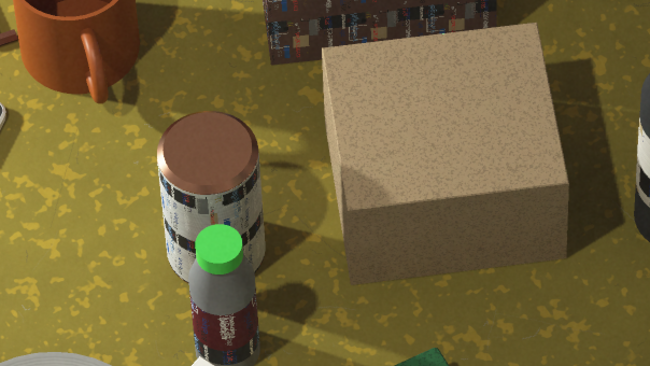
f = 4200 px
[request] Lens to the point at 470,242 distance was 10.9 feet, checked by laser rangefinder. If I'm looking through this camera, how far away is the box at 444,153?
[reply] 10.8 feet
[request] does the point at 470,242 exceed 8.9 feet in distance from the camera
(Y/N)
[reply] Y
